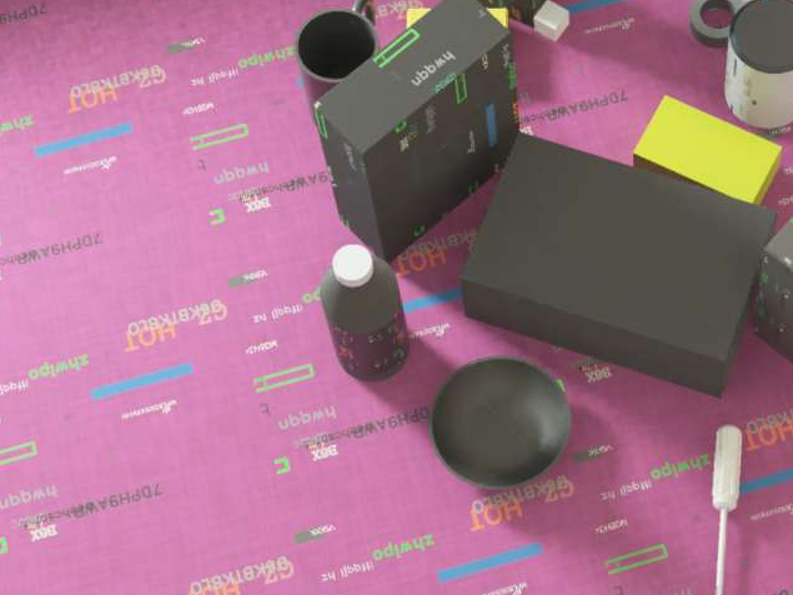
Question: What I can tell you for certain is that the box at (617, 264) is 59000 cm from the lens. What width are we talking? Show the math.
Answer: 59000 cm can't be right, so I'll go by the picture.
Distance from the camera ≈ 206.0 cm
Edge pixels: (586, 354), (645, 171)
Size in pixels = √((645 − 586)² + (354 − 171)²) = 192 px
Focal length ≈ 2490 px
Physical size = distance from the camera × size in pixels / focal length = 206.0 × 192 / 2490 = 15.9 cm
